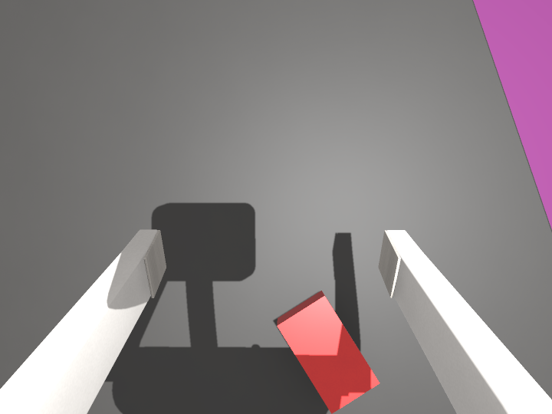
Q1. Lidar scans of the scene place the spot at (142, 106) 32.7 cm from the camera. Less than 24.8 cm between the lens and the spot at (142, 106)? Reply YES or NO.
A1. NO.

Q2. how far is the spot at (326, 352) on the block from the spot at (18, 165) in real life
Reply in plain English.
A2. The spot at (326, 352) on the block and the spot at (18, 165) are 30.7 cm apart.

